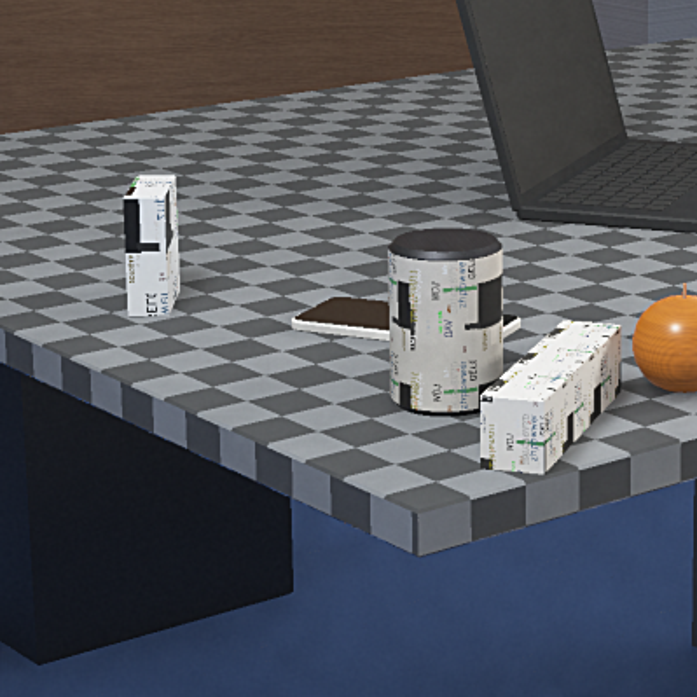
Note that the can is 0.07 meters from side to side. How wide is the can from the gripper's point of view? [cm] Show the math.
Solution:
Real span ≈ 7.0 cm (as stated)
No estimate is needed, so the answer is 7.0 cm.
